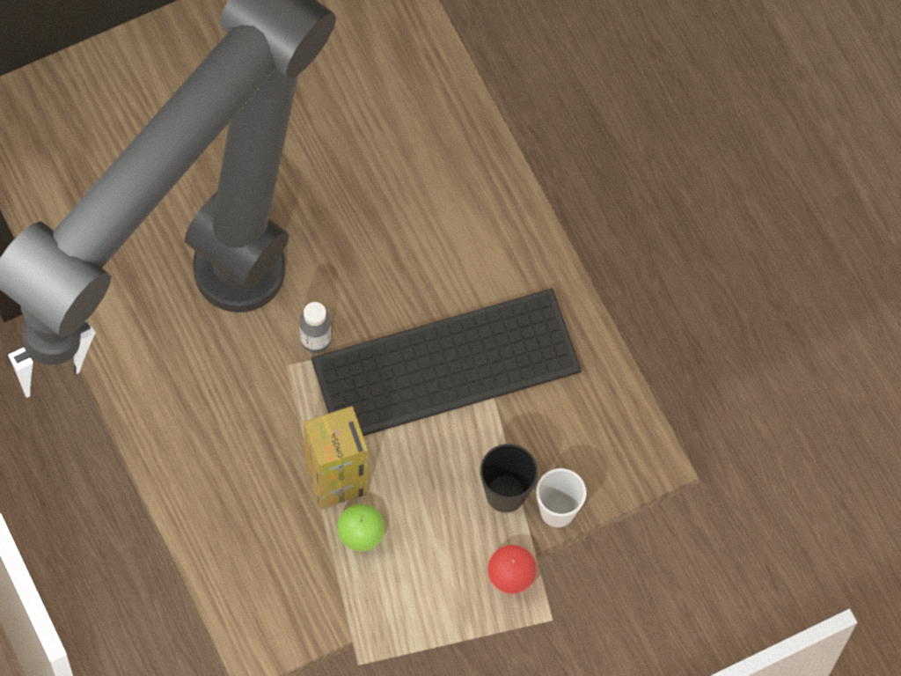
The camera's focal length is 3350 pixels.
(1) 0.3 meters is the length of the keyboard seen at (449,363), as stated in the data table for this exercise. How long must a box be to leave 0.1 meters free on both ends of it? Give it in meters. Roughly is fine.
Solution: 0.5
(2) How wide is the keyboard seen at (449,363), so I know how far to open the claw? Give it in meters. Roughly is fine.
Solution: 0.1
